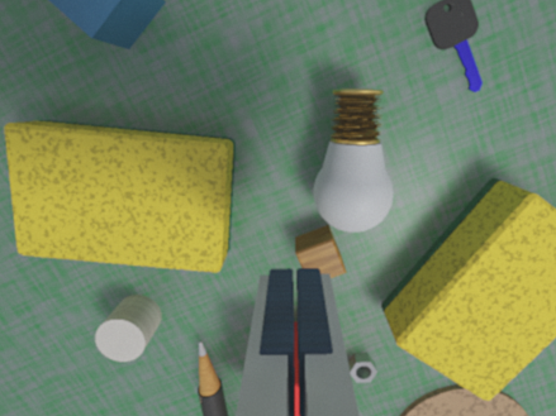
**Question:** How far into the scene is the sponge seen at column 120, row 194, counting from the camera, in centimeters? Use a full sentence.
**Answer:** In camera coordinates, the sponge seen at column 120, row 194 has a depth of 16.8cm.

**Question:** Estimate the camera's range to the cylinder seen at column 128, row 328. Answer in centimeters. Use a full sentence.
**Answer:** The depth of the cylinder seen at column 128, row 328 is 19.8cm.

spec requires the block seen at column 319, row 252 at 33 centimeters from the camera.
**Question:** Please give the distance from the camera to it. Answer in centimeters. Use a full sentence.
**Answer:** Seen from the camera, the block seen at column 319, row 252 lies at a depth of 17.7cm.

